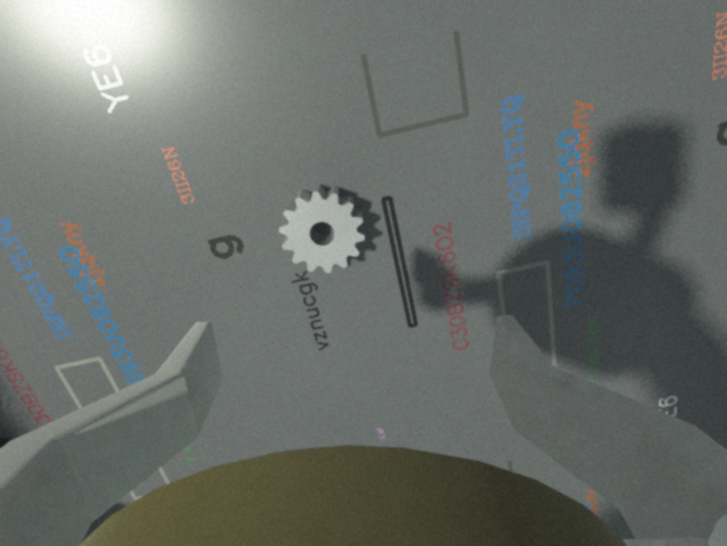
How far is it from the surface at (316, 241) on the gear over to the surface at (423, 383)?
11.8 cm

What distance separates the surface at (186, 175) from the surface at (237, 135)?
3.4 cm

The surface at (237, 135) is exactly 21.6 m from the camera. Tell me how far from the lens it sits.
That 21.6 m doesn't fit this picture. I'd estimate 21.6 cm.

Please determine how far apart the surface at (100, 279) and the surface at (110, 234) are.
2.8 cm

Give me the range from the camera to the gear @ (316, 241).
22.4 cm

